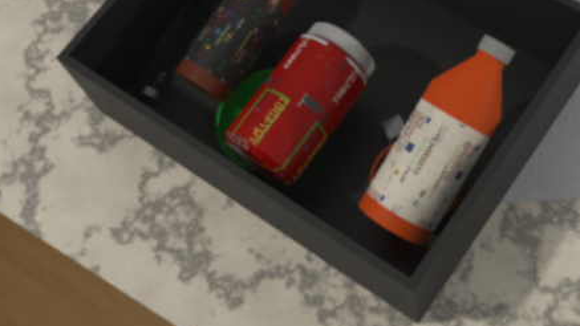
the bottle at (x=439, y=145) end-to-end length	18.3 cm
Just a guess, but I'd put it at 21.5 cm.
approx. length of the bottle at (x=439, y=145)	18.3 cm
